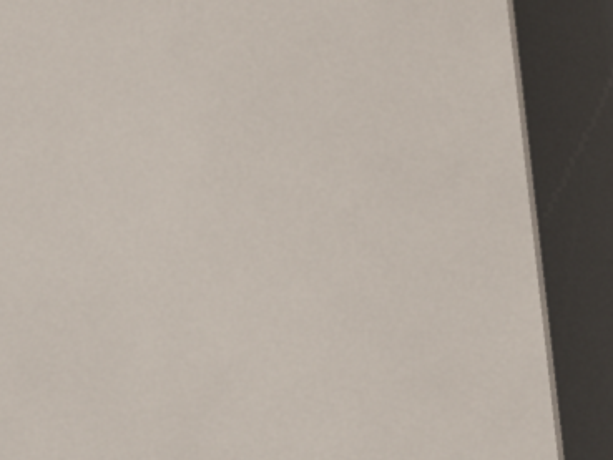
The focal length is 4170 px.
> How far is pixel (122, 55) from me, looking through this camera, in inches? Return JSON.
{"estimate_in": 21.6}
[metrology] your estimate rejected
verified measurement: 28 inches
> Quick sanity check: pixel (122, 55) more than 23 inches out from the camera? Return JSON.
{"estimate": true}
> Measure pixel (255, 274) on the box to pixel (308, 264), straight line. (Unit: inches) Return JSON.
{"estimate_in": 0.4}
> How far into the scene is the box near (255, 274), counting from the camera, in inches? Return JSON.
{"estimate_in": 27.3}
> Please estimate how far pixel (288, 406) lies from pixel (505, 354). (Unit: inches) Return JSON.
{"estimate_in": 1.4}
